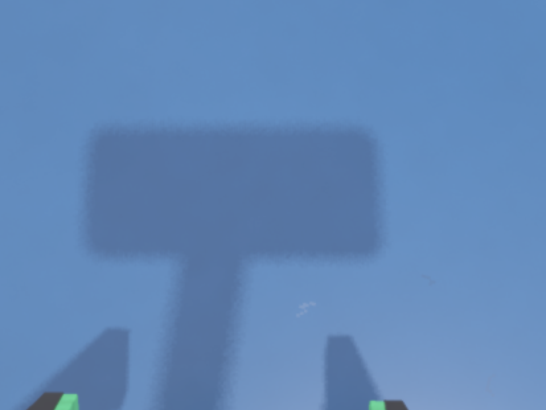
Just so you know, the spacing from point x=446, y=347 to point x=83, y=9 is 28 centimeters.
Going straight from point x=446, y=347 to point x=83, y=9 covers 28 centimeters.
